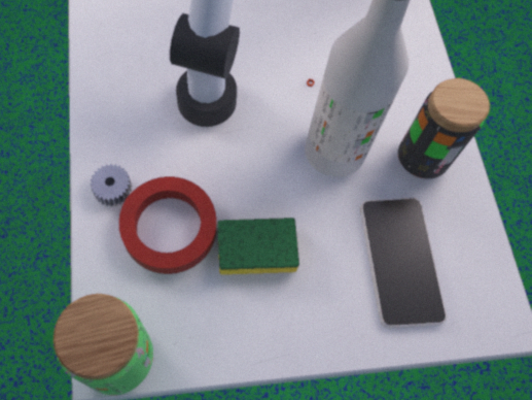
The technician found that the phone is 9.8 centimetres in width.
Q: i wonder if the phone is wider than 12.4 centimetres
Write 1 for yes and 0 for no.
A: 0
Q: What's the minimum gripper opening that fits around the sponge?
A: 8.2 centimetres
